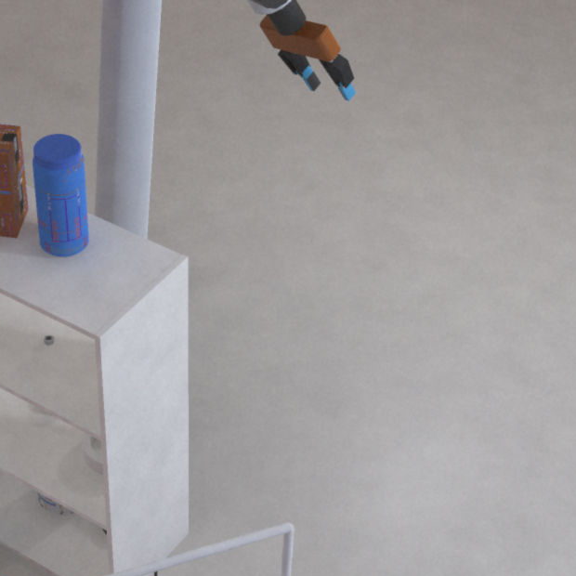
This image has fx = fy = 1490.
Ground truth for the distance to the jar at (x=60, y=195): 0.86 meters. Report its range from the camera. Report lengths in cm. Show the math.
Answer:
Depth = 86.0 cm (given)
No estimate is needed, so the answer is 86.0 cm.
